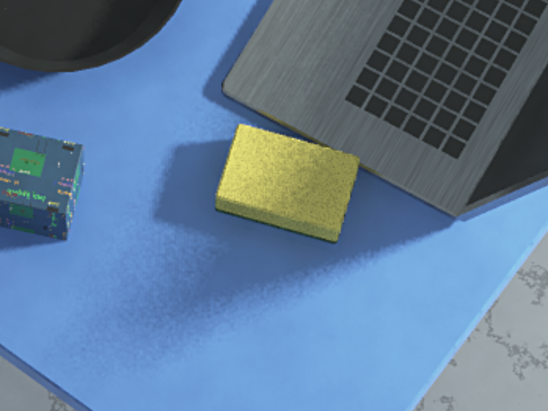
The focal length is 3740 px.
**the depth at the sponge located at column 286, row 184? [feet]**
10.4

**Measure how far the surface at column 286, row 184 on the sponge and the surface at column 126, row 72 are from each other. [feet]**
0.6

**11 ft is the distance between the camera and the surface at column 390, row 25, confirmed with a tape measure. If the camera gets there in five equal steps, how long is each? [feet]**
2.2

